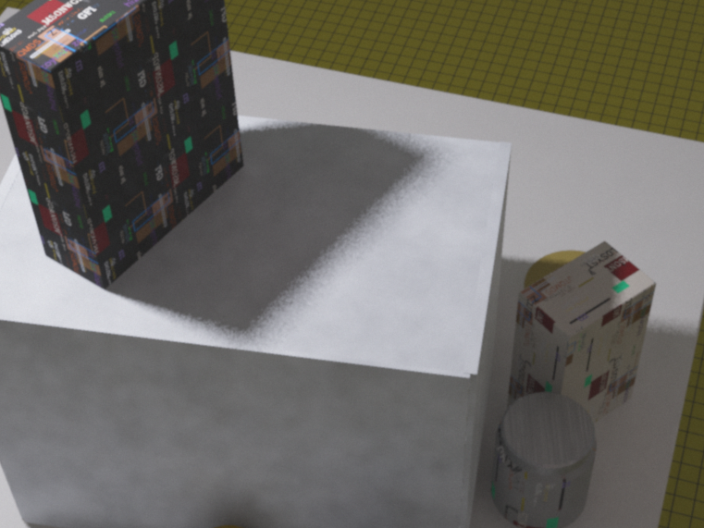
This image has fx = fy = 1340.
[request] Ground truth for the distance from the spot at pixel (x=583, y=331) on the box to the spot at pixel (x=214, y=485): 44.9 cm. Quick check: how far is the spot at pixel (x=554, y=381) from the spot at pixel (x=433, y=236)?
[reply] Straight line: 29.8 cm.
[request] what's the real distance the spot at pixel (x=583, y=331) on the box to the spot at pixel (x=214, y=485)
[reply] The answer is 44.9 cm.
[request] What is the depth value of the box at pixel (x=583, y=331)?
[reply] The depth is 151.3 cm.
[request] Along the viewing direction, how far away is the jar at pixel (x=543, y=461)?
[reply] Depth: 149.1 cm.
